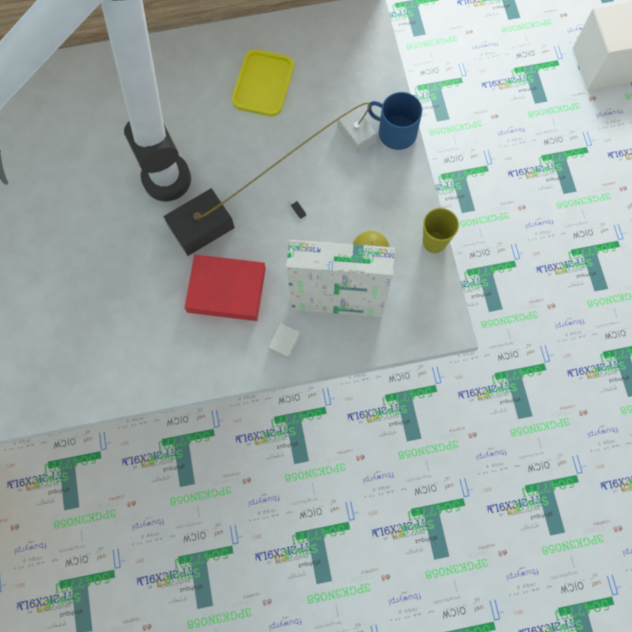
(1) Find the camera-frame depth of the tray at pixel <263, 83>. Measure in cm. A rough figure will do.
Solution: 182 centimeters
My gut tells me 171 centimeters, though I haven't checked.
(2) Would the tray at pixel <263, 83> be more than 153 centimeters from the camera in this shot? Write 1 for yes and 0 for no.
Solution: 1
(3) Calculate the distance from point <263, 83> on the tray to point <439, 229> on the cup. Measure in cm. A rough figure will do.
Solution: 56 centimeters
